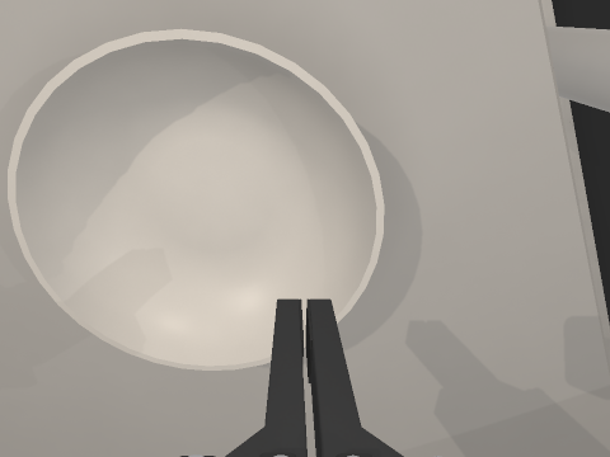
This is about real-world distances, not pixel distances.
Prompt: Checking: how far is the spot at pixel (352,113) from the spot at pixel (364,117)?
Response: roughly 5 millimetres

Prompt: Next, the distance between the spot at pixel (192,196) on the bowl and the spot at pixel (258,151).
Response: roughly 38 millimetres

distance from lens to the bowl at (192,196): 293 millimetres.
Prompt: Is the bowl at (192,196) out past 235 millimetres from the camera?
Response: yes

